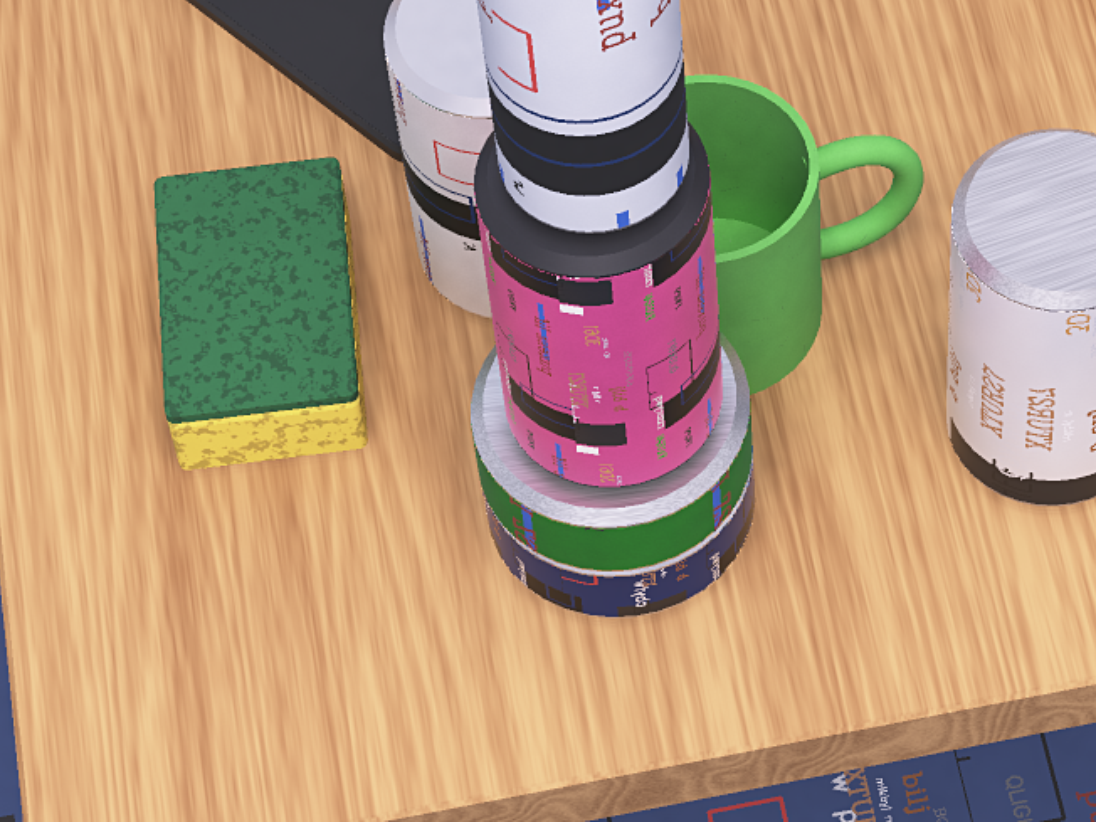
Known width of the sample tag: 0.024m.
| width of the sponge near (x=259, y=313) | 0.06m |
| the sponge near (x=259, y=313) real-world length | 0.1m |
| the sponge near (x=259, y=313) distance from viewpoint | 1.28m |
